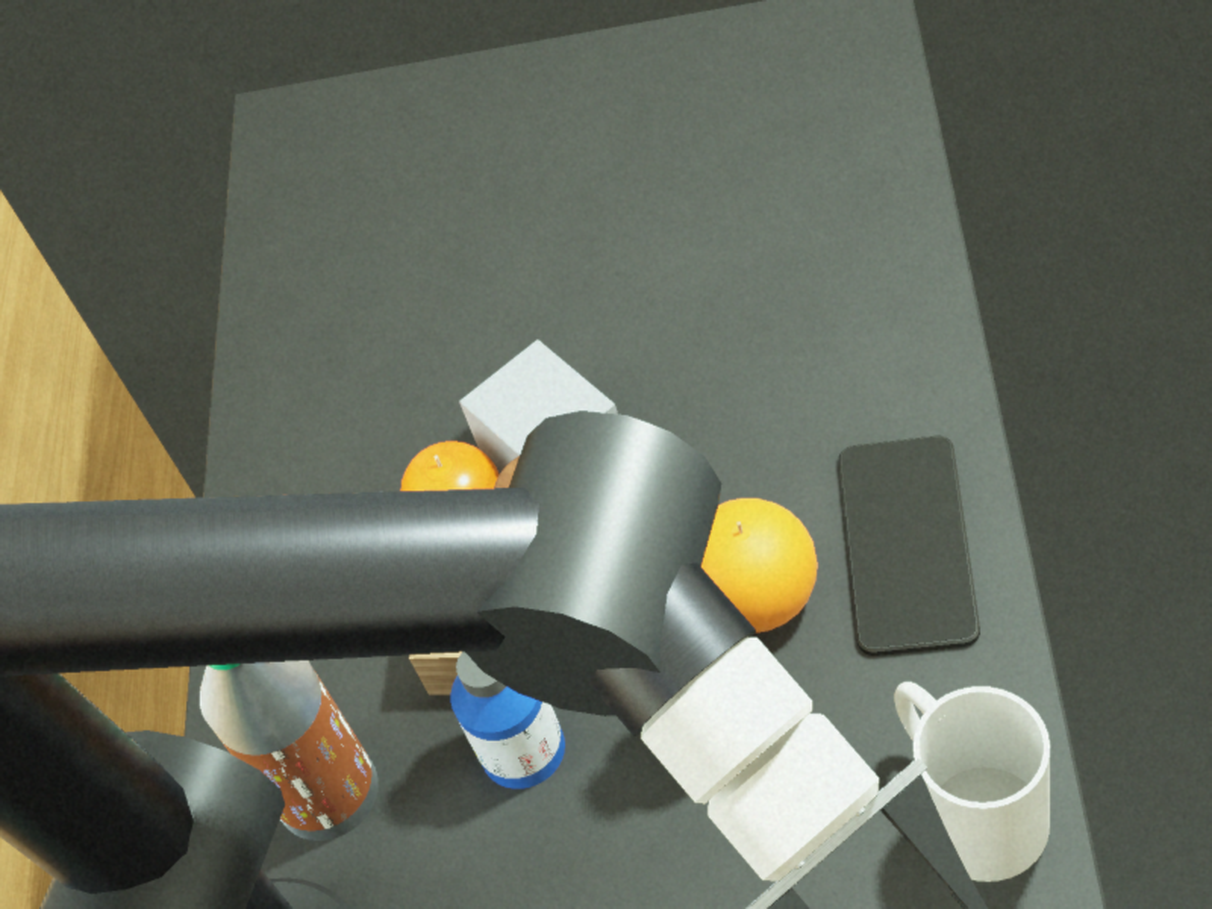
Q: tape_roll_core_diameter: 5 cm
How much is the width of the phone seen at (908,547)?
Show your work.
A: Distance from the camera: about 124.8 cm
Endpoints: (848, 552), (966, 539)
Apparent span = sqrt((966 - 848)^2 + (552 - 539)^2) = 119 px
Focal length: about 1970 px
True span = distance from the camera * apparent span / focal length = 124.8 * 119 / 1970 = 7.5 cm
